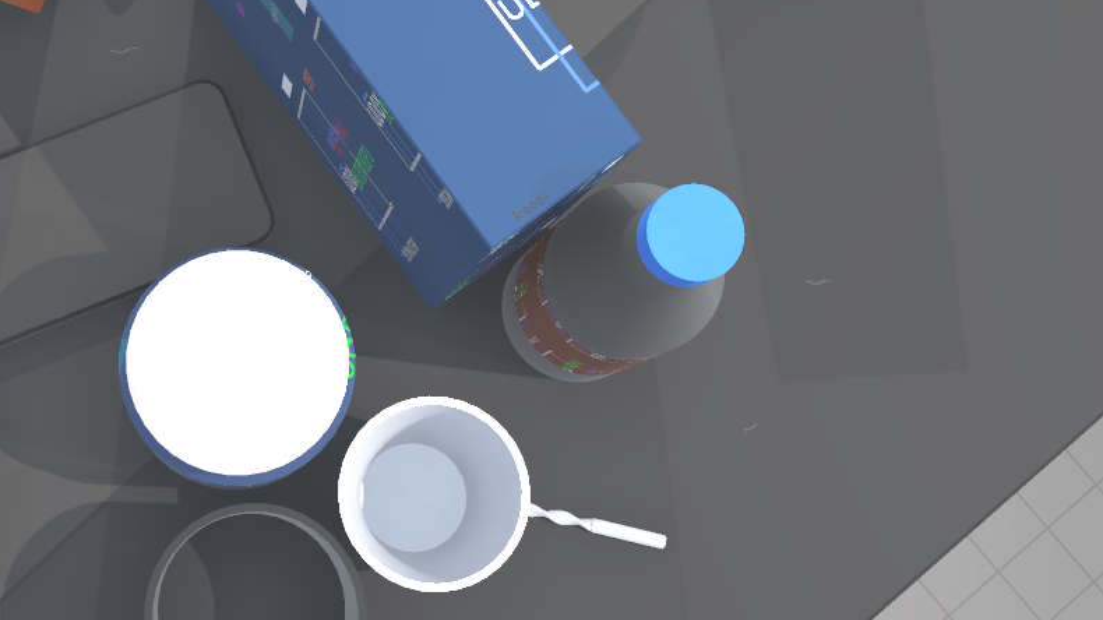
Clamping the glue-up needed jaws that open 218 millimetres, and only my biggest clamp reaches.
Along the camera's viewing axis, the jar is 800 millimetres out.
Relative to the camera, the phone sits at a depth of 902 millimetres.
